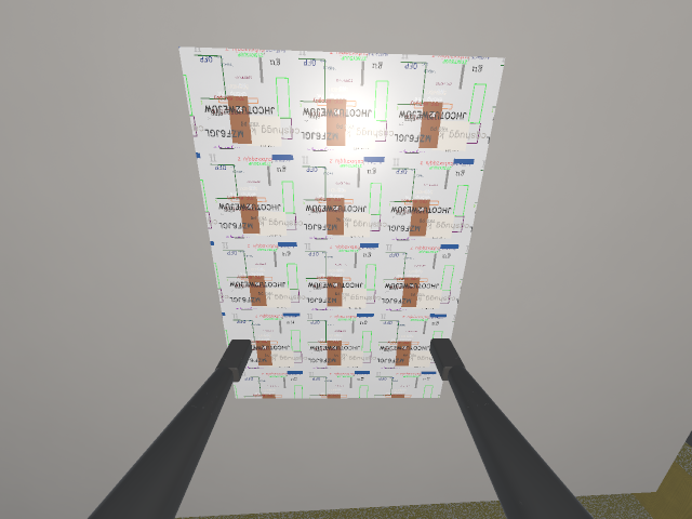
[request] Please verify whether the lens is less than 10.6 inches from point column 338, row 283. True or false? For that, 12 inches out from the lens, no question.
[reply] False
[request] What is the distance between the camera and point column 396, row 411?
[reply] 14.8 inches.
